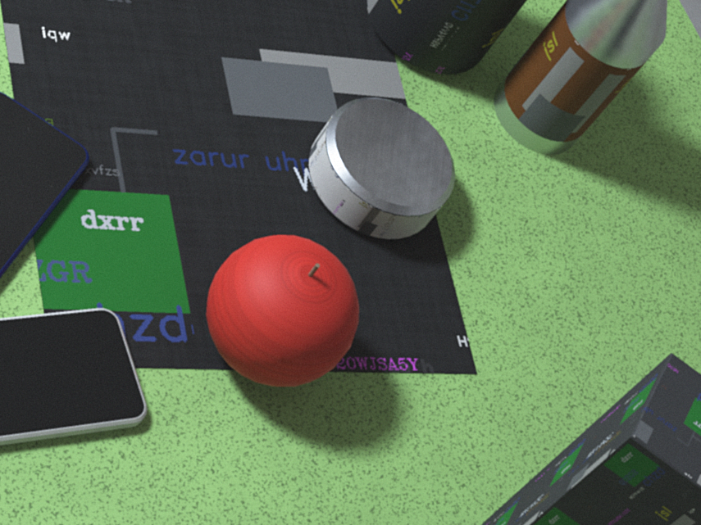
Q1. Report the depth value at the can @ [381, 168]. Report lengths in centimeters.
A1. Approximately 113.8 centimeters.

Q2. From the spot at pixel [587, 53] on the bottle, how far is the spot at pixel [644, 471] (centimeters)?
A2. Approximately 35.8 centimeters.

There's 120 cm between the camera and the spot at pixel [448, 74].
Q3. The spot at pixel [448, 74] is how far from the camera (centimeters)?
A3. 120 centimeters, as you mentioned.

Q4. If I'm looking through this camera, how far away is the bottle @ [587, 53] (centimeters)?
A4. 113.5 centimeters.

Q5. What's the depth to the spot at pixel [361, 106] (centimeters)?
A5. 111.6 centimeters from the camera.

